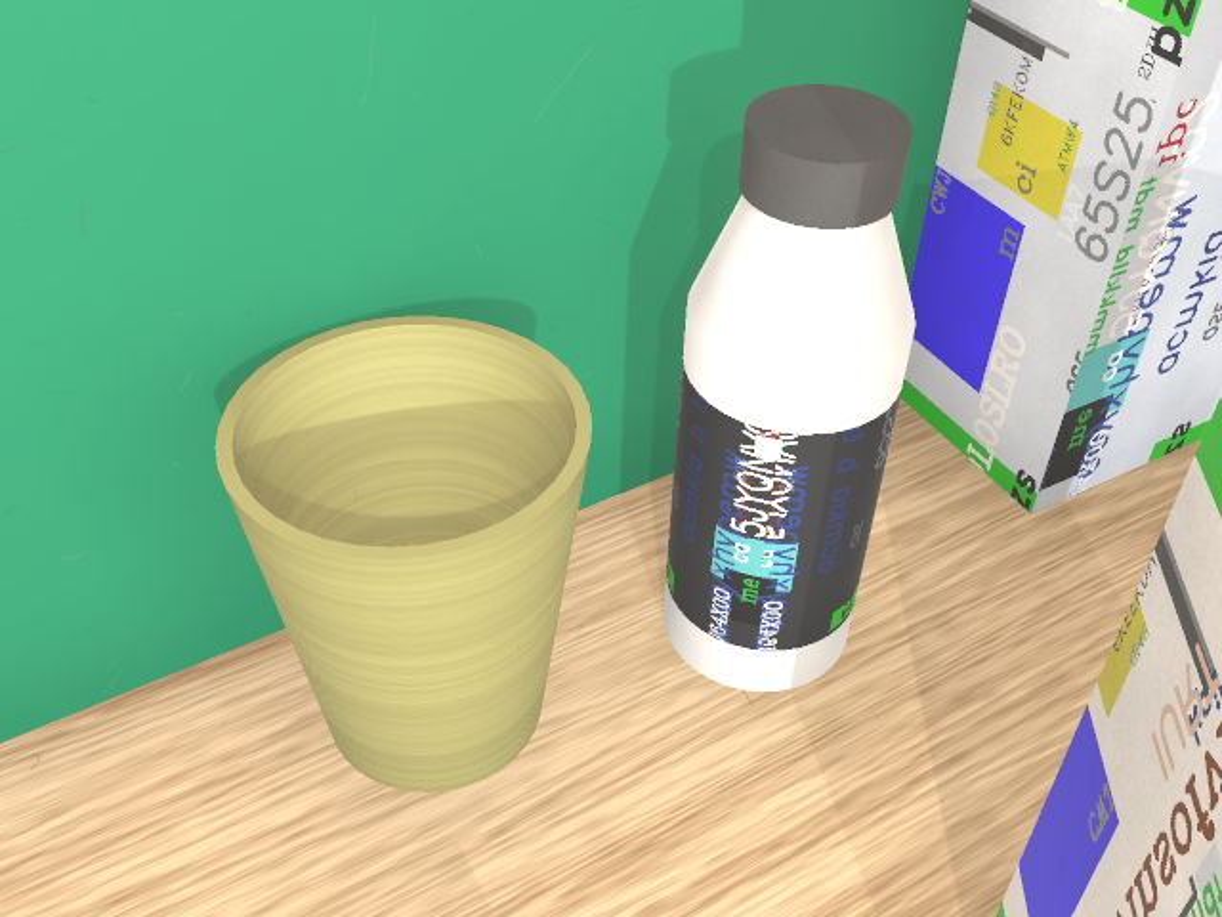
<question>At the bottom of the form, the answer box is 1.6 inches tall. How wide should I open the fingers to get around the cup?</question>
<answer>~2.5 inches</answer>
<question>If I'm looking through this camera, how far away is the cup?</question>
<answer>~11.4 inches</answer>
